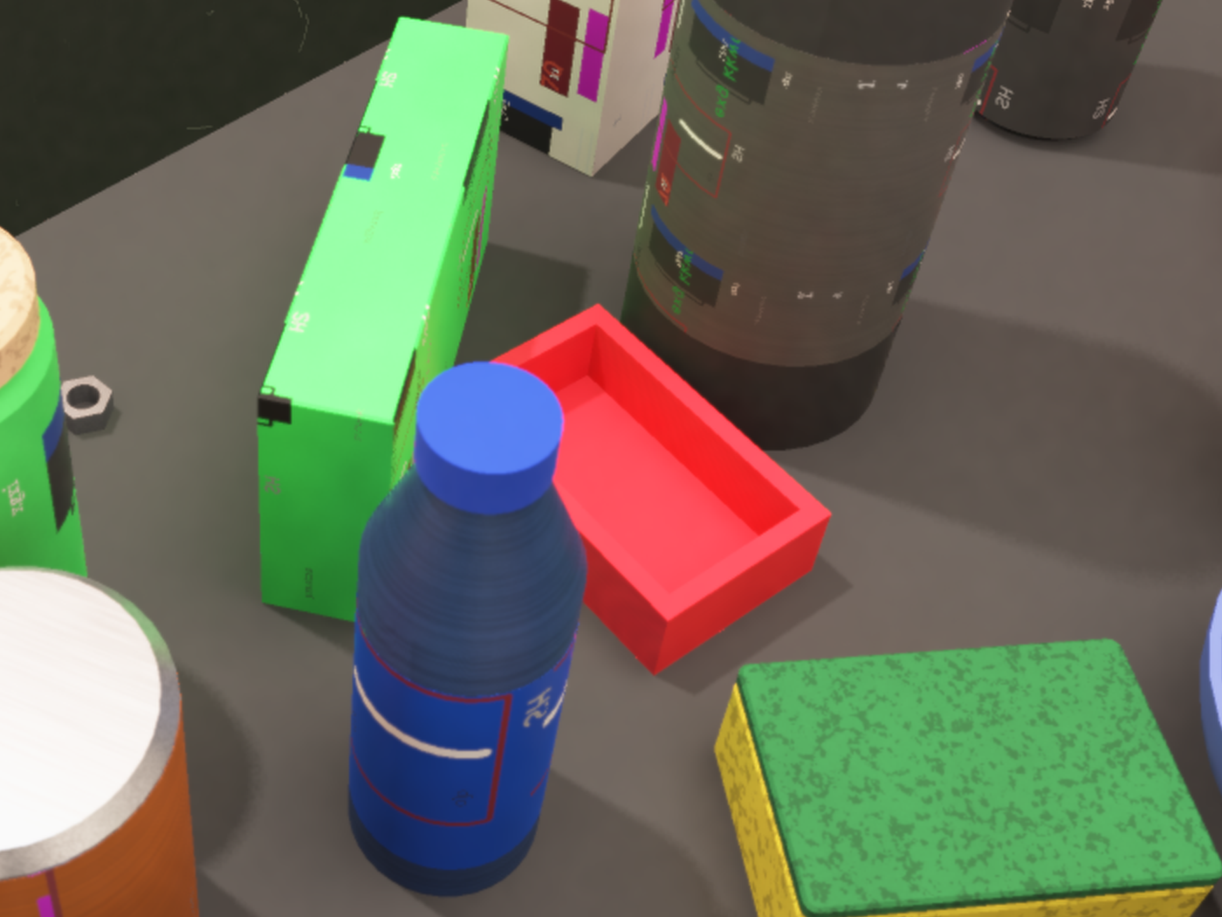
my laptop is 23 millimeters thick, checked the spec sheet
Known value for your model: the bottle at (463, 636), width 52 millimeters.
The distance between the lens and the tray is 584 millimeters.
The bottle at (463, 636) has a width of 52 millimeters.
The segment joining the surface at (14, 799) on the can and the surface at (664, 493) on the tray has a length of 274 millimeters.
